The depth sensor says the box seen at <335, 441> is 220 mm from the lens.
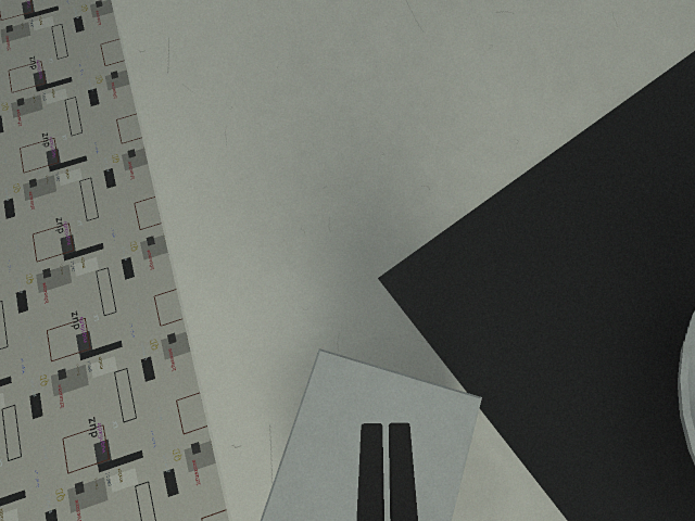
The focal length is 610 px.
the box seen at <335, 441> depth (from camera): 220 mm.
